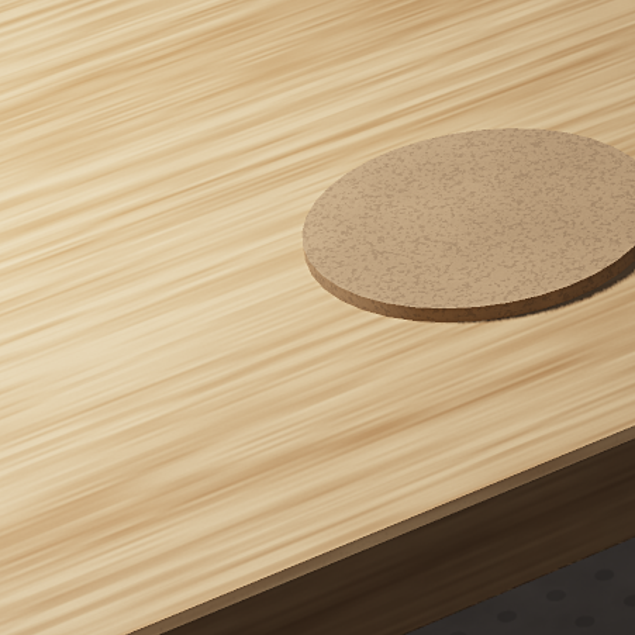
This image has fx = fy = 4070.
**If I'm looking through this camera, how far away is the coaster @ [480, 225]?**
Around 1.019 m.

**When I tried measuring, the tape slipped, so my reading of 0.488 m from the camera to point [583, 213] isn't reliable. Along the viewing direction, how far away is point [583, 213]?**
Around 1.018 m.

